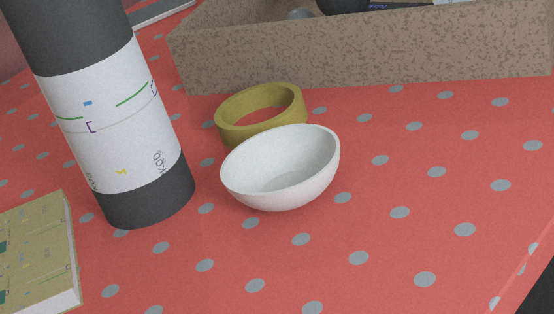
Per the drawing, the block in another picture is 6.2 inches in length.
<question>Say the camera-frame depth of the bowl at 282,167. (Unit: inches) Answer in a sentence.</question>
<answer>The bowl at 282,167 has a depth from the camera of 25.5 inches.</answer>
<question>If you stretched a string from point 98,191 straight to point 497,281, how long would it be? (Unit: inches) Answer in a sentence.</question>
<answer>A straight line from point 98,191 to point 497,281 would be 13.4 inches long.</answer>
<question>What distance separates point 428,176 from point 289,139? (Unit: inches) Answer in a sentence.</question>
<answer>The distance from point 428,176 to point 289,139 is 5.1 inches.</answer>
